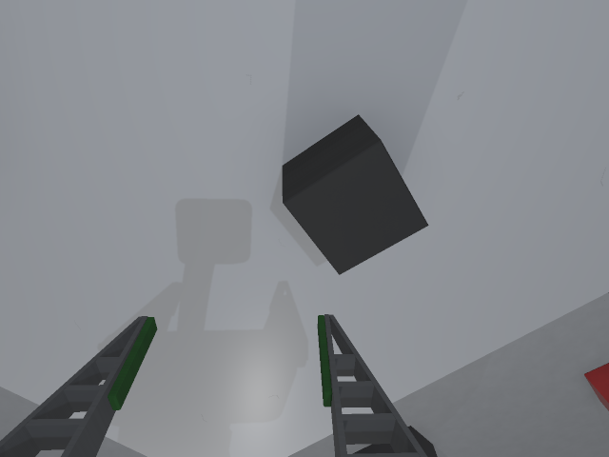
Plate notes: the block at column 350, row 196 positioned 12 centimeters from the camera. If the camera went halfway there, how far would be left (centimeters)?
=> 6 centimeters
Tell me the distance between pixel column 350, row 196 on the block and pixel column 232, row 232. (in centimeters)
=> 7 centimeters
